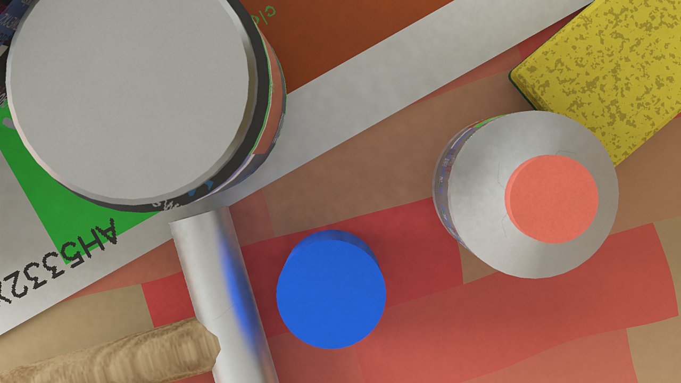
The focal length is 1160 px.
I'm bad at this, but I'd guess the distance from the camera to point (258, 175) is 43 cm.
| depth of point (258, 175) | 52 cm |
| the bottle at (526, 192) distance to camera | 39 cm |
